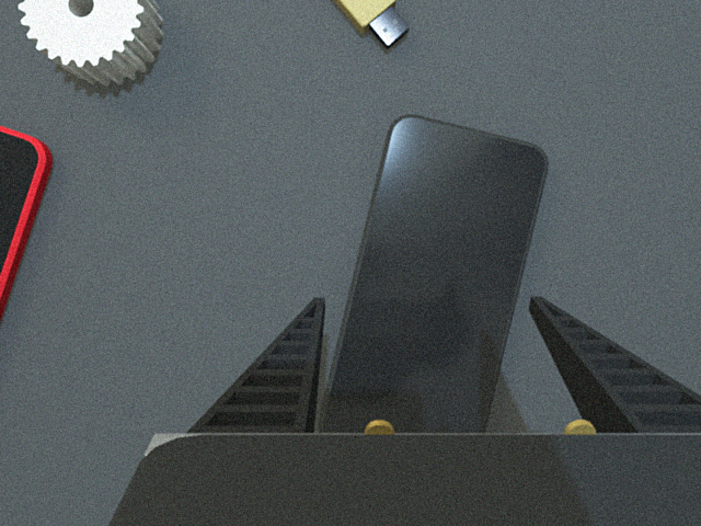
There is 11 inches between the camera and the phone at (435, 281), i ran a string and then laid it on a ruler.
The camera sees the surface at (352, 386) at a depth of 11 inches.
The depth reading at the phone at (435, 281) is 11 inches.
